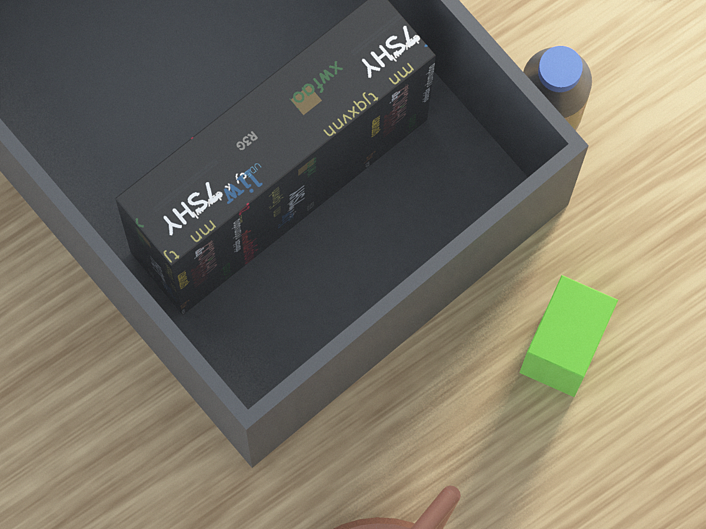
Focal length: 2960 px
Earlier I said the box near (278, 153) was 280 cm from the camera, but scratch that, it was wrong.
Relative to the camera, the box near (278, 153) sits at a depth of 199 cm.
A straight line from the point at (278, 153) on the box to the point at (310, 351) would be 20 cm long.
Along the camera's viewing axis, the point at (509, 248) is 212 cm out.
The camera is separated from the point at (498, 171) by 216 cm.
